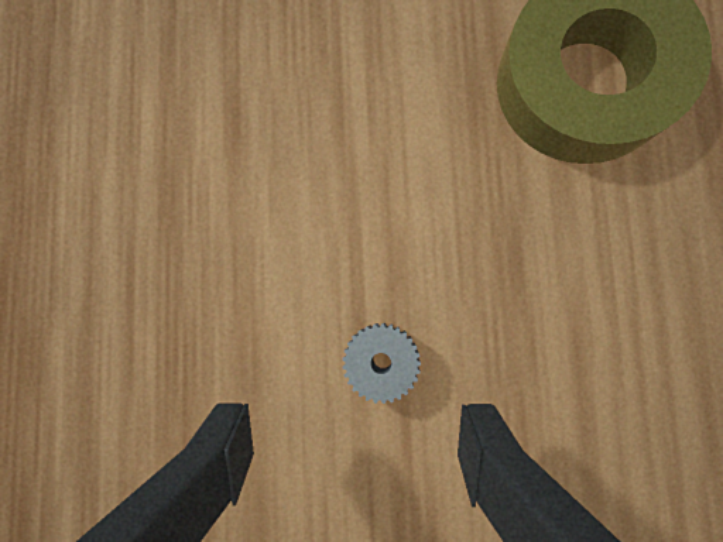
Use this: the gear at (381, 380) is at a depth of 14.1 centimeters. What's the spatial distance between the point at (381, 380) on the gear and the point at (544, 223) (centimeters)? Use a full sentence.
Going straight from the point at (381, 380) on the gear to the point at (544, 223) covers 8.6 centimeters.
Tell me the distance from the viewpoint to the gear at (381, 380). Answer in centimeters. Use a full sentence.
The gear at (381, 380) has a depth from the camera of 14.1 centimeters.
